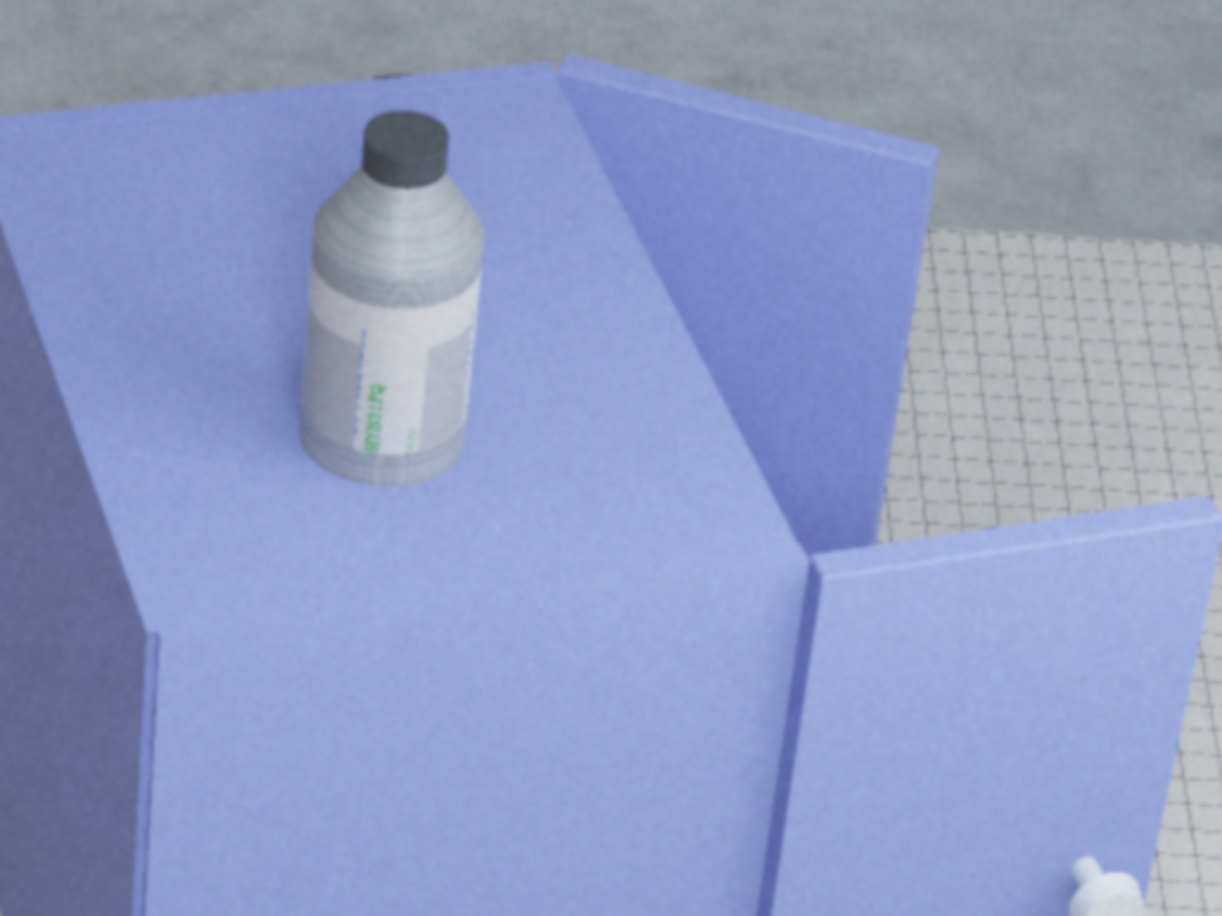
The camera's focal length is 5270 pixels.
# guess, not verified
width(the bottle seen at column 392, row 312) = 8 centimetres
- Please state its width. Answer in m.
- 0.06 m
